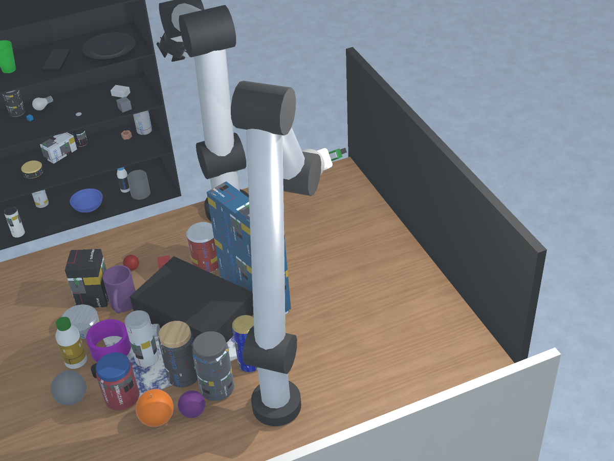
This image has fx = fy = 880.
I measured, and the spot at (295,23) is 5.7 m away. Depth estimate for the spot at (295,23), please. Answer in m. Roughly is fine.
5.7 m.
